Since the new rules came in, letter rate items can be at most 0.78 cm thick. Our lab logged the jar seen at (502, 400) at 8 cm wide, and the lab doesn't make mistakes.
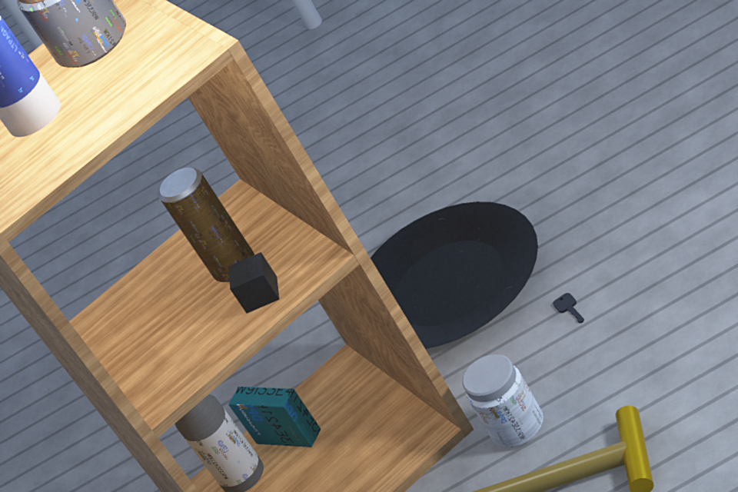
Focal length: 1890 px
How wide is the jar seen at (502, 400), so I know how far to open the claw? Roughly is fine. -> 8 cm.
